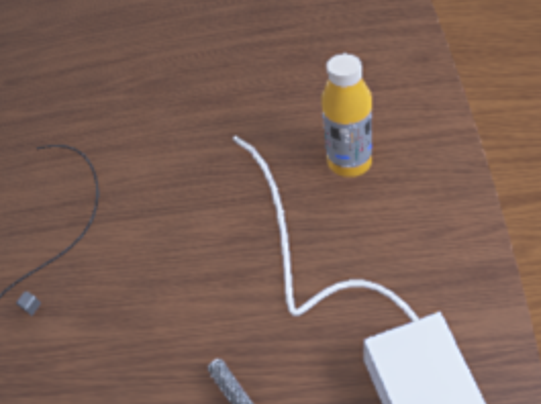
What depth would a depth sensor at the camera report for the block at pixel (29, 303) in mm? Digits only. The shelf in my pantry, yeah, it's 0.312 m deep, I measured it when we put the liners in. 576
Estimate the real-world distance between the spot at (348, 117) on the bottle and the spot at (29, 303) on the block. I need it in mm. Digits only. 360
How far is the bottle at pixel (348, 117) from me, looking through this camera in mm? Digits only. 564
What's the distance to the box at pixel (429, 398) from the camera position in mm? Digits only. 436
